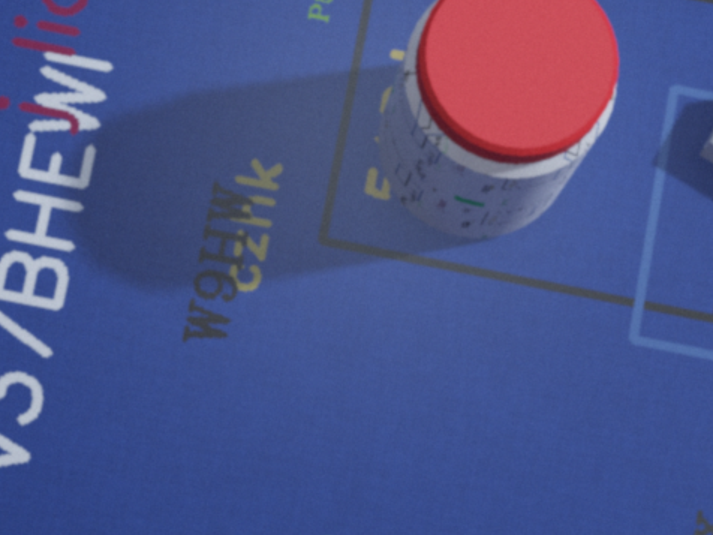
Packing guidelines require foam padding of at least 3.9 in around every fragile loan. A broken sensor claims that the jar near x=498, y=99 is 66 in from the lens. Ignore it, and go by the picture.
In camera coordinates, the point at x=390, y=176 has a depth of 36 in.
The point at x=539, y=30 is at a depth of 33 in.
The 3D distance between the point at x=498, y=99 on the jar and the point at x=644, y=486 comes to 7 in.
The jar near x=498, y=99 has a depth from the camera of 33 in.
